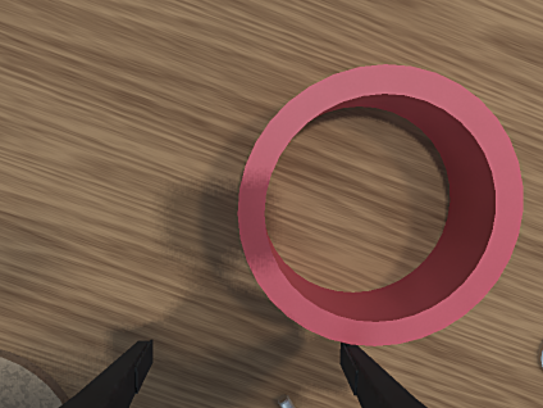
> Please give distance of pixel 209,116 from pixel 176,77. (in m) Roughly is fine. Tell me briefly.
~0.02m
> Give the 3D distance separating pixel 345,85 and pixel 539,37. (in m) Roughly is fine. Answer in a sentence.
I get 0.09m.
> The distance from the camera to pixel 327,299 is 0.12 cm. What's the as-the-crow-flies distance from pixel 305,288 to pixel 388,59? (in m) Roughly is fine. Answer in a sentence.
They're about 0.09m apart.
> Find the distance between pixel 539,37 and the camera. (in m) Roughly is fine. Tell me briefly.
0.12m.
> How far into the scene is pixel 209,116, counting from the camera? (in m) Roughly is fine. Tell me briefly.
Close to 0.12m.
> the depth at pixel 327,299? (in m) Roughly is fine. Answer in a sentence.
That 0.12 cm doesn't fit this picture. I'd estimate 0.12m.
